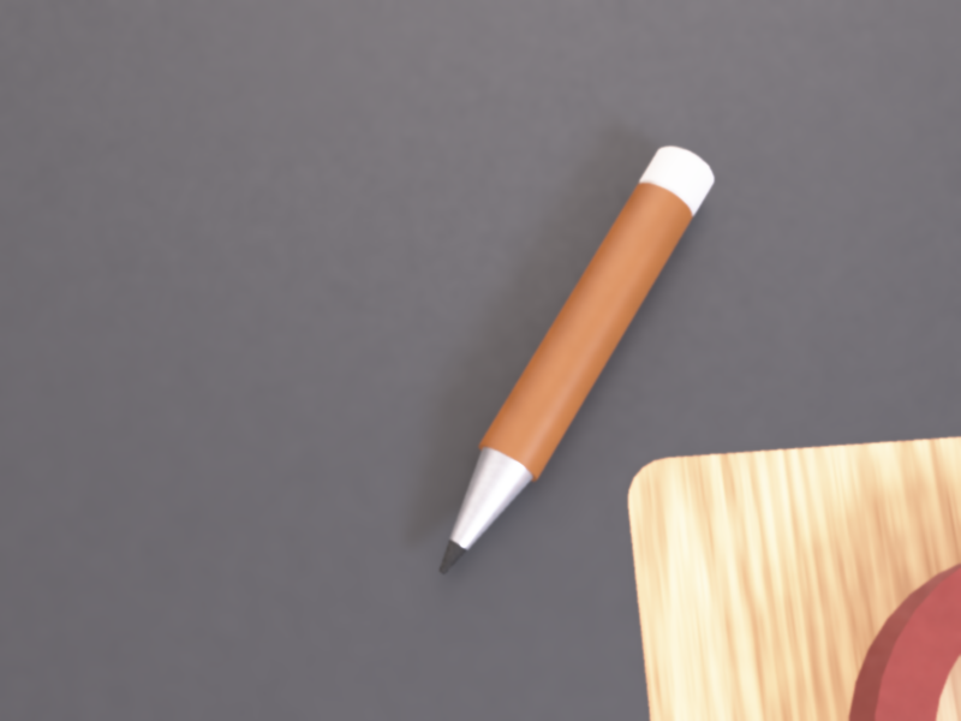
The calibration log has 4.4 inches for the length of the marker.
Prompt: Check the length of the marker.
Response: 4.4 inches

